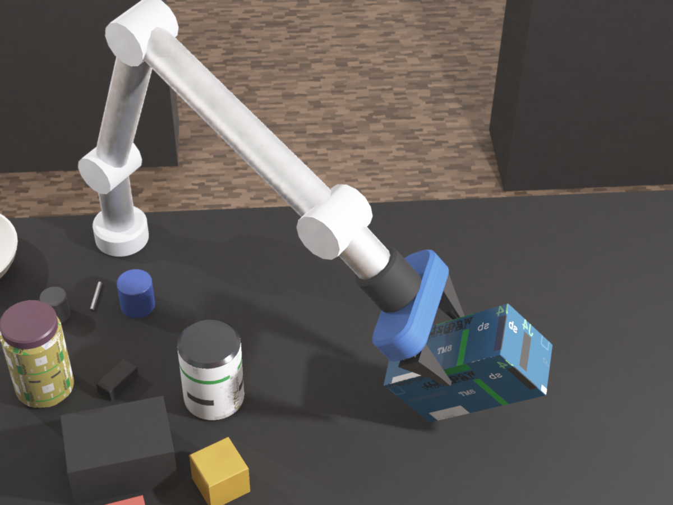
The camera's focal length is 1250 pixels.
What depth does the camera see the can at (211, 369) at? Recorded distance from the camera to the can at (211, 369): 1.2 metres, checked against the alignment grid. Depth: 1.2 metres.
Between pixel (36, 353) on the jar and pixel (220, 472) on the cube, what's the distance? I get 0.21 metres.
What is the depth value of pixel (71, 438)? 1.18 metres from the camera.
